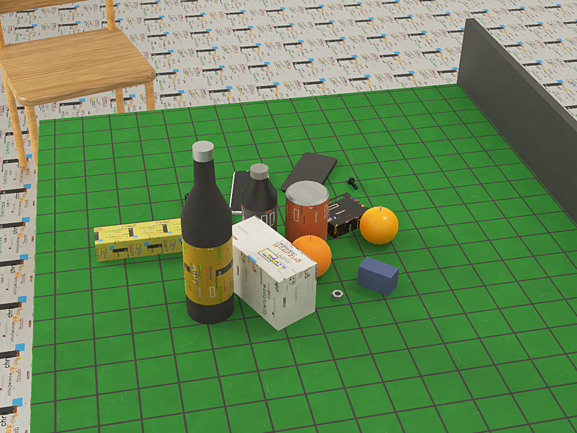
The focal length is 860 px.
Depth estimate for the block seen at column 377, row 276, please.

1.4 m

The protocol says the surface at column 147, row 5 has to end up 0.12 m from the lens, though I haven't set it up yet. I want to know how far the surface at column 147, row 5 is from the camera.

4.38 m

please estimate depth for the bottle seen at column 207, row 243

1.25 m

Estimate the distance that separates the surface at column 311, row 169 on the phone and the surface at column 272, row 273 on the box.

0.45 m

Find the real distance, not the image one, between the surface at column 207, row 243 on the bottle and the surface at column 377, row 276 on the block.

0.3 m

